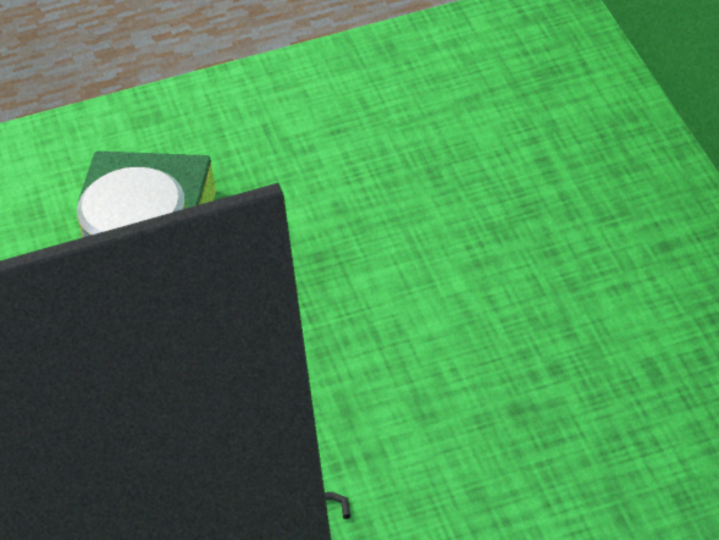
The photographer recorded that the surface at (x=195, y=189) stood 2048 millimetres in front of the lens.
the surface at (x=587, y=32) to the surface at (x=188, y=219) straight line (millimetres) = 1132
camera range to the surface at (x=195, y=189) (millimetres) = 2048
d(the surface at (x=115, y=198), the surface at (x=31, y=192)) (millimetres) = 257
